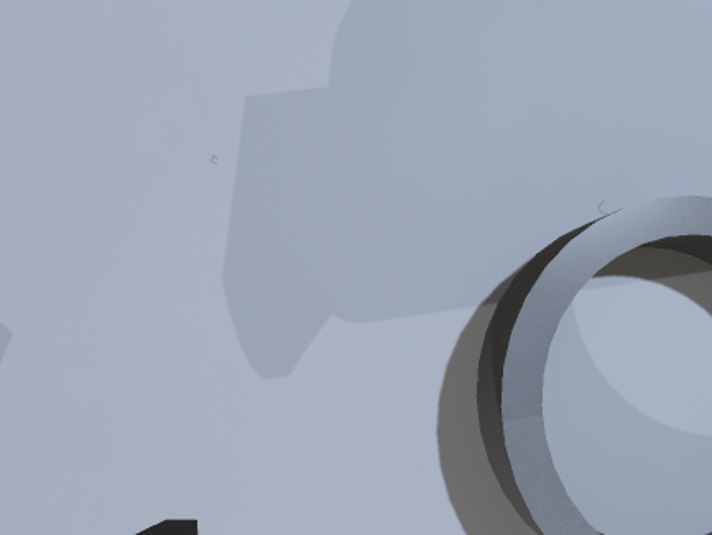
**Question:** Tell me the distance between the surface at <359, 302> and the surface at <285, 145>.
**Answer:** About 0.044 m

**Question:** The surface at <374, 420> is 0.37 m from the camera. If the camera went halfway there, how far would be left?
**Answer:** 0.185 m

